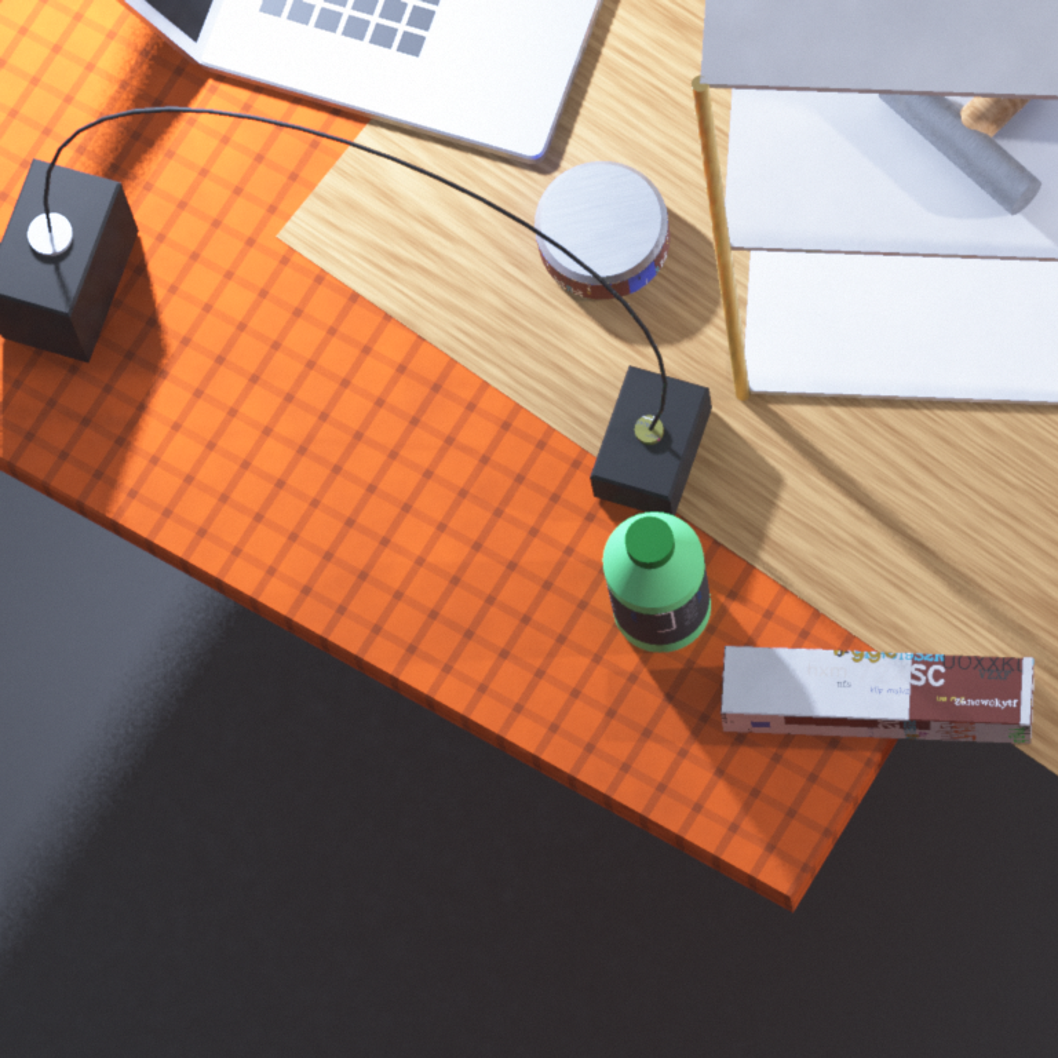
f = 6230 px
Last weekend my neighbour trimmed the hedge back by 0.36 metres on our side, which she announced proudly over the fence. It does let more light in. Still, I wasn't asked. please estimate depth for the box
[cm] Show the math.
Actual size ≈ 19.1 cm
Endpoints: (723, 688), (1032, 700)
Size in the image = √((1032 - 723)² + (700 - 688)²) = 309 px
Distance from the camera = focal length × actual size / size in the image = 6230 × 19.1 / 309 = 385.1 cm
